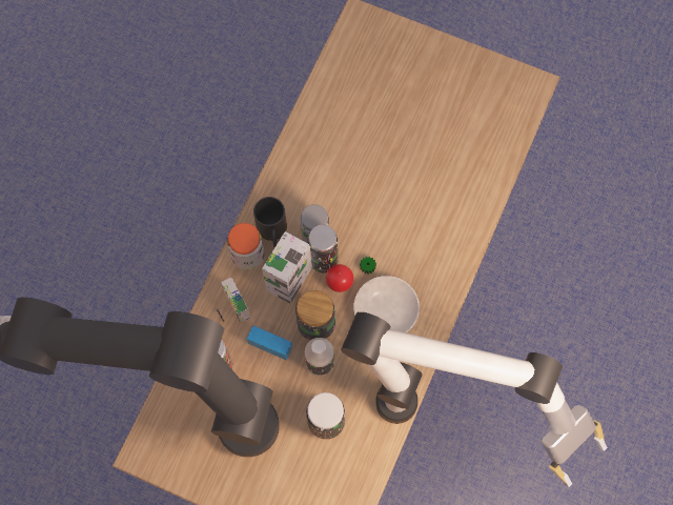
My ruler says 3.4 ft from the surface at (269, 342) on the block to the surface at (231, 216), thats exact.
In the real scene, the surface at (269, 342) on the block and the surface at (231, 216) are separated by 3.4 ft, point to point.
